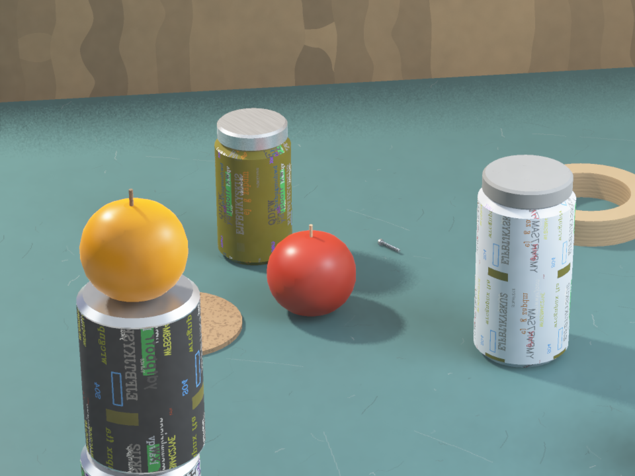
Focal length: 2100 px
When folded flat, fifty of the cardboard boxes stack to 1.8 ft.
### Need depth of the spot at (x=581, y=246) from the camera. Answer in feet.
That's 6 ft.

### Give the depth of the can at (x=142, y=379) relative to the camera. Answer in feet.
Estimated at 4 ft.

